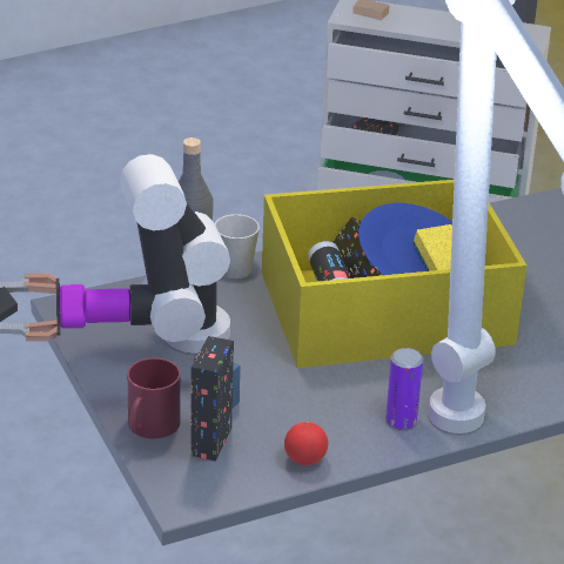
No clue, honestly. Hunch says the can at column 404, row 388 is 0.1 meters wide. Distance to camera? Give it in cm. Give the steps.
Actual size ≈ 5.2 cm
Edges: (388, 387), (419, 390)
Apparent size = √((419 − 388)² + (390 − 387)²) = 31 px
Focal length ≈ 1700 px
Depth = focal length × actual size / apparent size = 1700 × 5.2 / 31 = 285.2 cm
